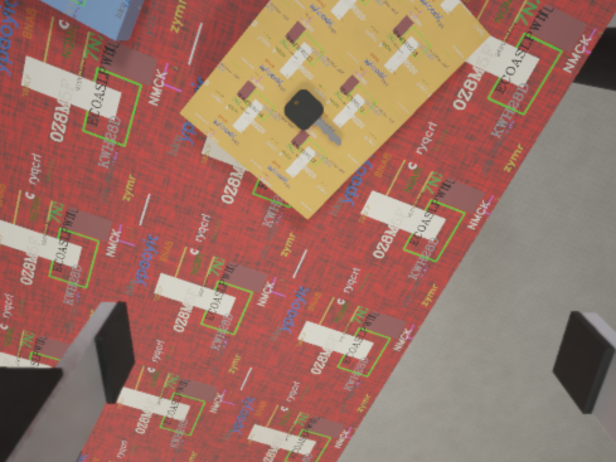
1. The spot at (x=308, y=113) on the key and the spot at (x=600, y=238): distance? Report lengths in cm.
approximately 148 cm
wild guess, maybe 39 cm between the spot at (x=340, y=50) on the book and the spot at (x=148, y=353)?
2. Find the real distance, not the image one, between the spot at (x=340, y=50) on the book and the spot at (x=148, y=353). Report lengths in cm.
approximately 38 cm
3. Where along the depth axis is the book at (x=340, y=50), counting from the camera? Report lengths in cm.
approximately 34.1 cm
